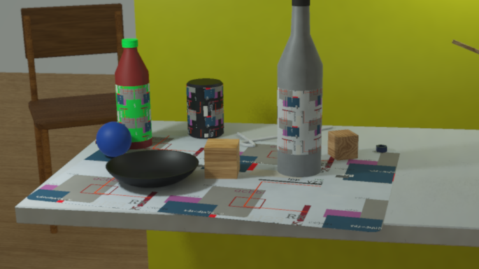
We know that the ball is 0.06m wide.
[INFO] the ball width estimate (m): 0.06
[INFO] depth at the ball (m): 1.28
